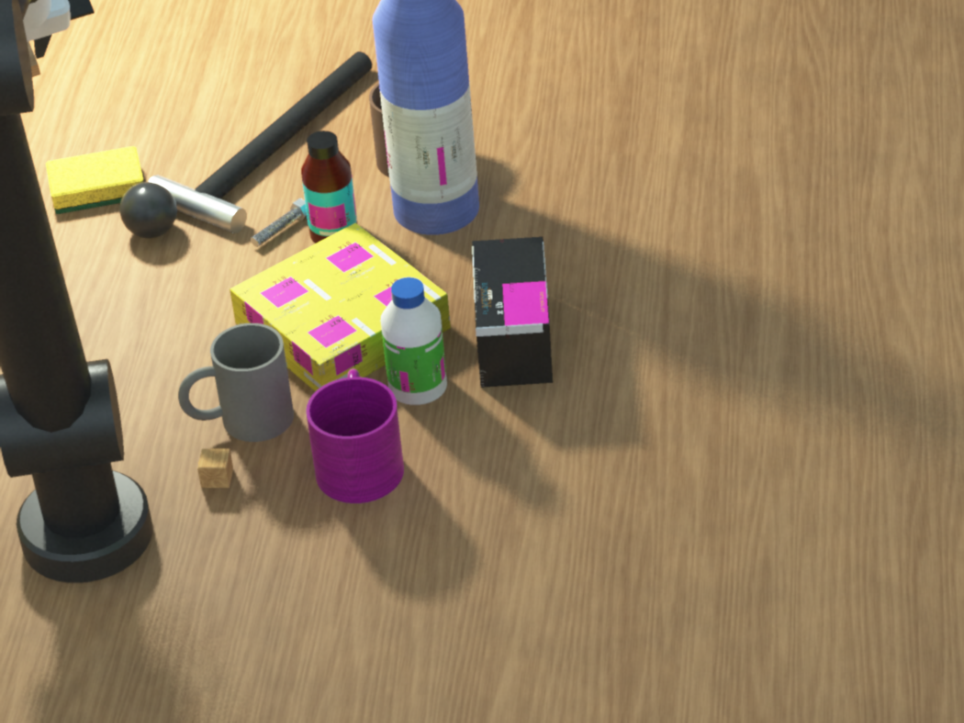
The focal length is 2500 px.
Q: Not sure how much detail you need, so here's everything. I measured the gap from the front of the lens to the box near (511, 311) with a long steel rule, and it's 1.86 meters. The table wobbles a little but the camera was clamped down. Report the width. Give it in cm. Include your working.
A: Depth = 186.0 cm, as given
Edge pixels: (474, 314), (548, 309)
Size in the image = sqrt((548 - 474)^2 + (314 - 309)^2) = 74 px
Real size = depth * size in the image / focal length = 186.0 * 74 / 2500 = 5.5 cm
